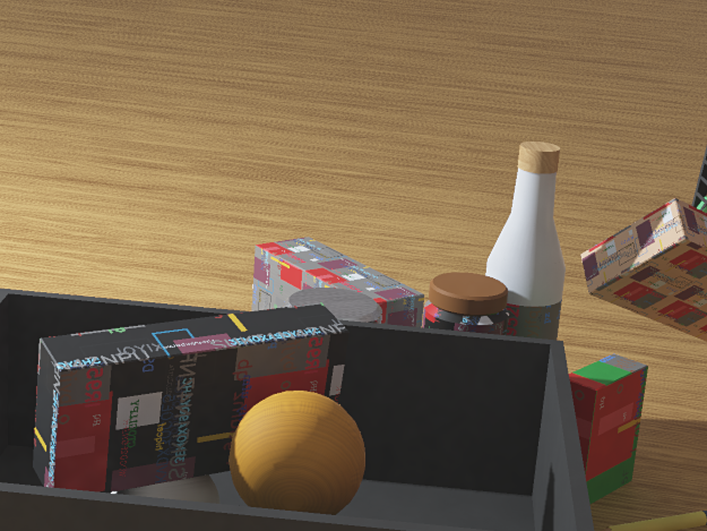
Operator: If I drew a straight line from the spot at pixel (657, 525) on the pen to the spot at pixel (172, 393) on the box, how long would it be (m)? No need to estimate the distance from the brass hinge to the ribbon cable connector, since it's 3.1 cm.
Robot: 0.368 metres.
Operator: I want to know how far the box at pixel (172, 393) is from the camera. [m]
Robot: 0.909 metres.
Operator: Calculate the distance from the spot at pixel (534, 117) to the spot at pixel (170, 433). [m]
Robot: 1.471 metres.
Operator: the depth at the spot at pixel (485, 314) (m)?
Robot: 1.106 metres.
